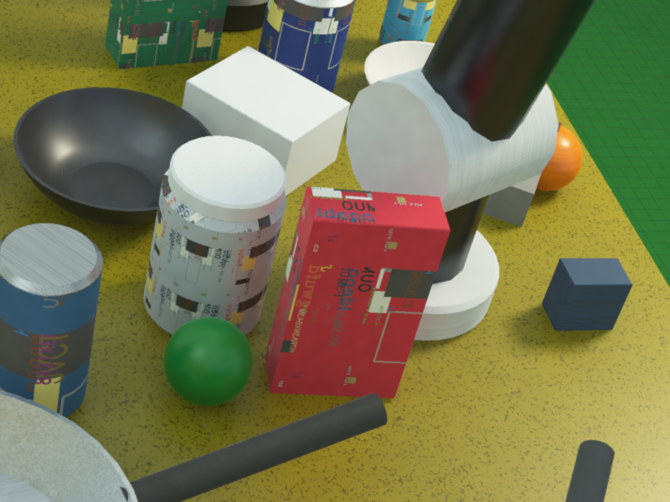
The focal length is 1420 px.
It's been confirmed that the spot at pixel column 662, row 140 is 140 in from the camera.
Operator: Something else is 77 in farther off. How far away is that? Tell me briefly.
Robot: Going by the figure you gave, it's 217 in.
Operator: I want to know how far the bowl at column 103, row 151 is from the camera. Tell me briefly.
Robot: 53.9 in.
